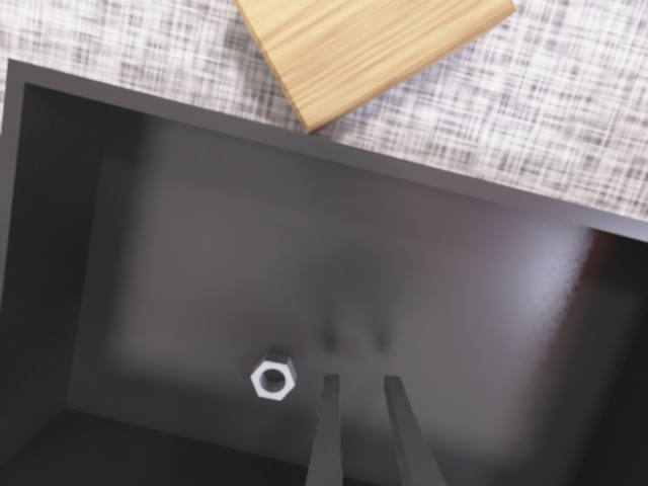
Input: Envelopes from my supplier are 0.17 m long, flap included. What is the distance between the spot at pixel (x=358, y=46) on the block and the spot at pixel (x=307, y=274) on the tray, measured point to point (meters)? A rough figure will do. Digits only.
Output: 0.07
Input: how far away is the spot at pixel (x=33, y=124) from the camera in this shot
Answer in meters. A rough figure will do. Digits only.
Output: 0.11
